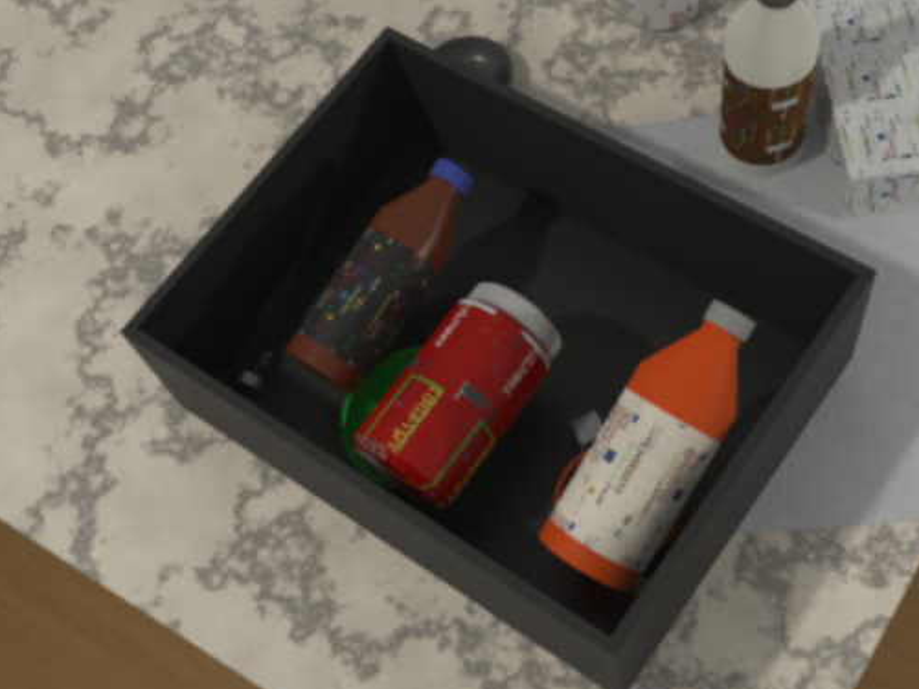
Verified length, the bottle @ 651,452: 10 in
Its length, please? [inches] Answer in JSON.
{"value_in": 10}

